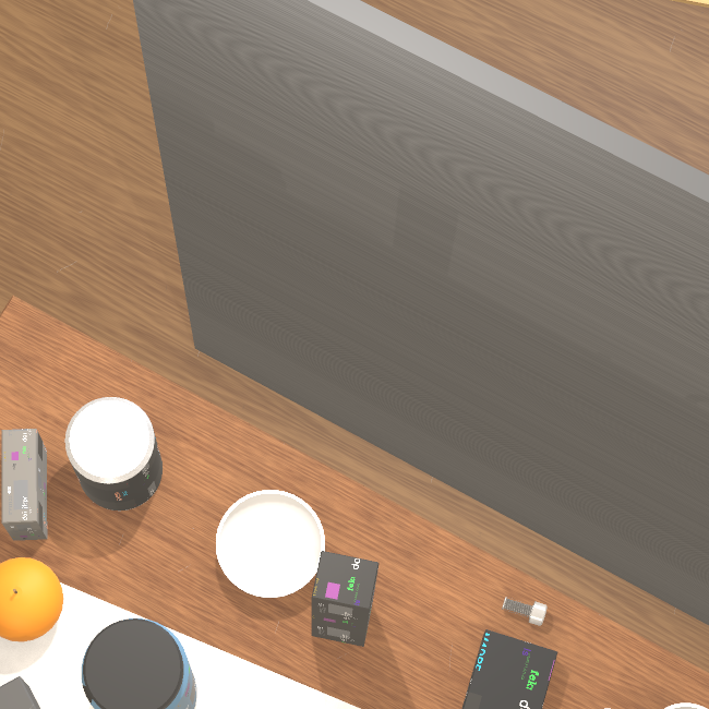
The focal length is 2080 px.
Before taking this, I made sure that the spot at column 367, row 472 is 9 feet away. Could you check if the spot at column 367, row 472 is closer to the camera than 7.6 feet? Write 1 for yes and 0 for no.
0

